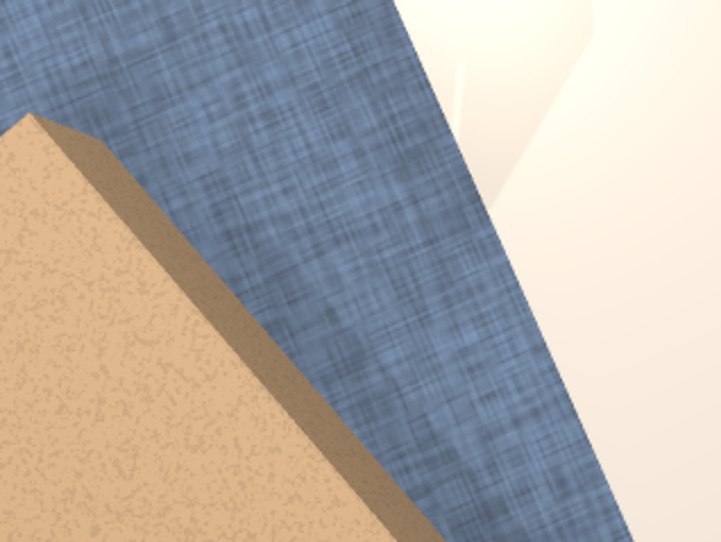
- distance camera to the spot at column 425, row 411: 21.7 cm
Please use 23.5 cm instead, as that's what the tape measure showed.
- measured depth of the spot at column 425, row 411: 23.5 cm
